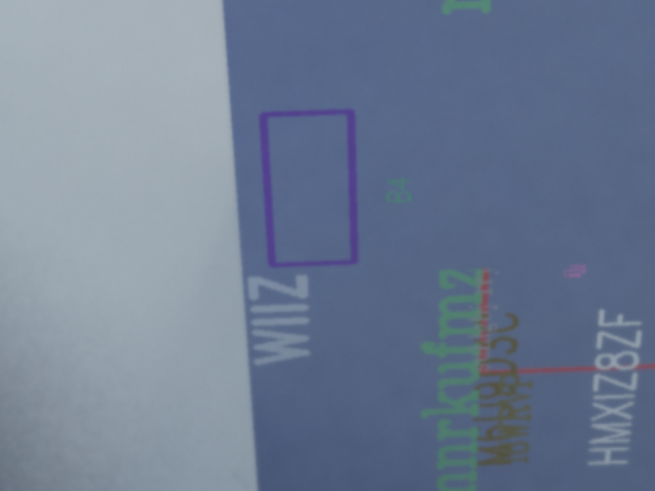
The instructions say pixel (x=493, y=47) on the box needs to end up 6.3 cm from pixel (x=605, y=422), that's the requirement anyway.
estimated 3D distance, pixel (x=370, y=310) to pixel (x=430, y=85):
4.5 cm
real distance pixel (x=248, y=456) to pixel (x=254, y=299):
9 cm
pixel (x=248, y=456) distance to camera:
47.2 cm
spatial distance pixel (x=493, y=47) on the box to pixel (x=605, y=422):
8 cm
